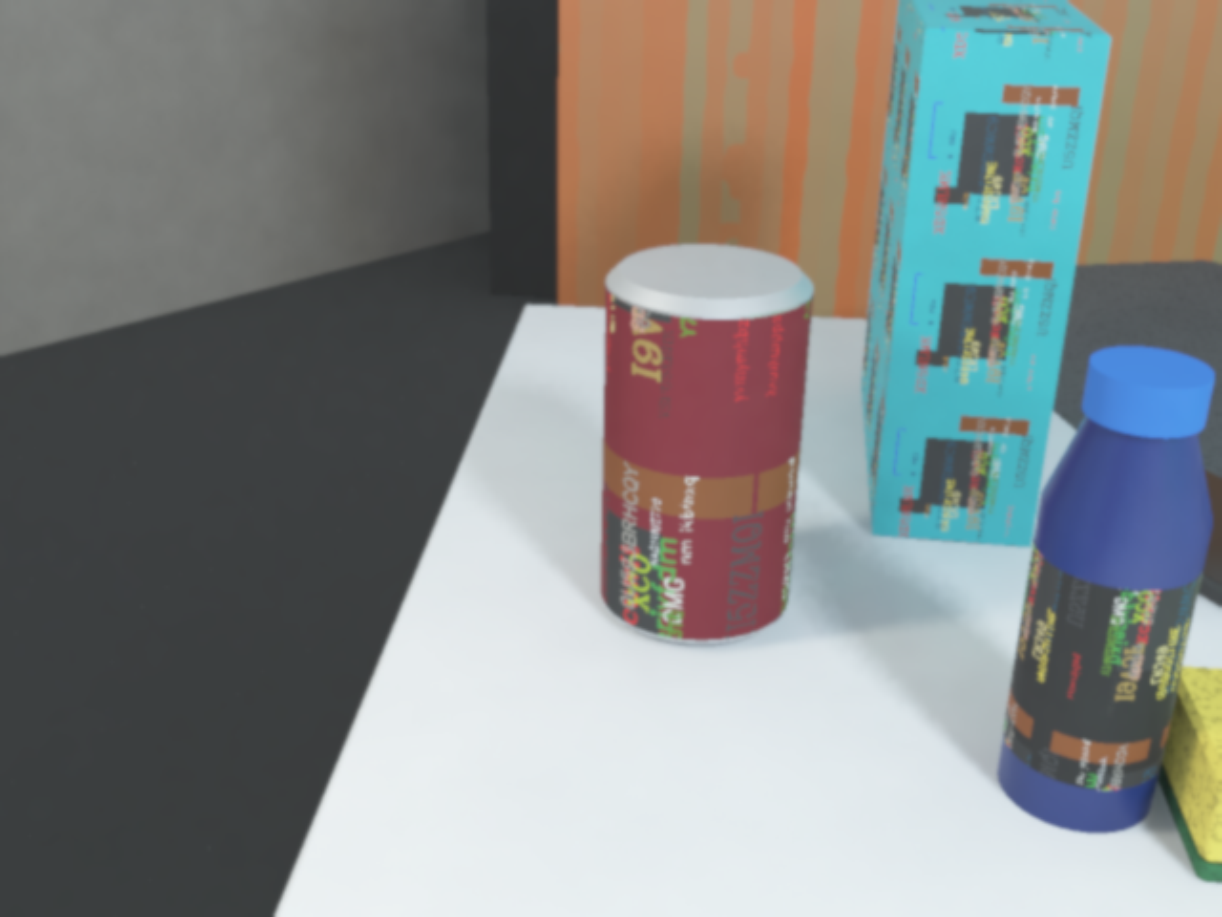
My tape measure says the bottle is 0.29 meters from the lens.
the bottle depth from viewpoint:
0.29 meters
